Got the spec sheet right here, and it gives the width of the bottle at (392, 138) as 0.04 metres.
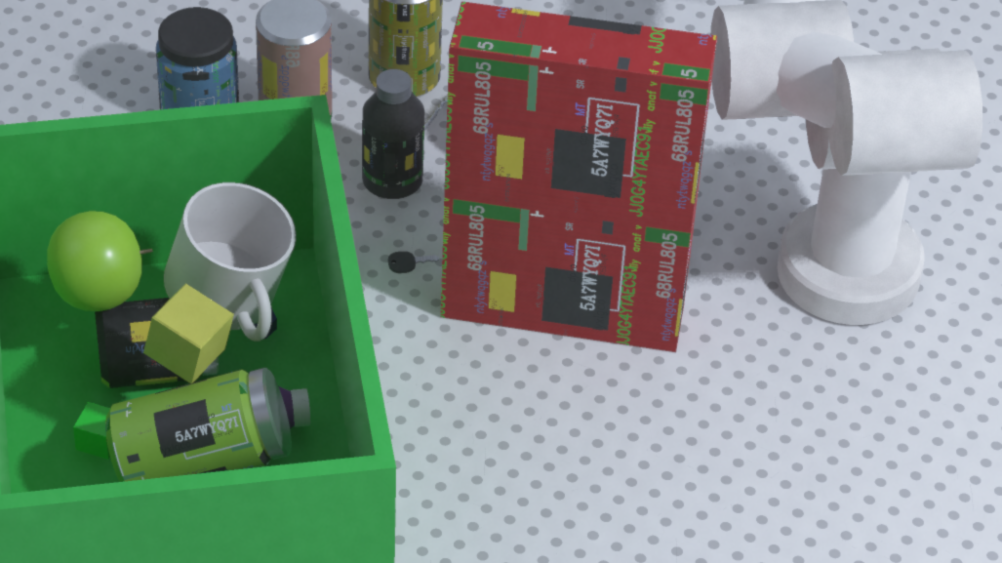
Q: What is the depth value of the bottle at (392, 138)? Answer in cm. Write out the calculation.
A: True span ≈ 4.0 cm (from the question)
Edges: (362, 134), (423, 134)
Span in the image = 423 − 362 = 61 px
Focal length ≈ 2880 px
Depth = focal length × true span ÷ span in the image = 2880 × 4.0 ÷ 61 = 188.9 cm
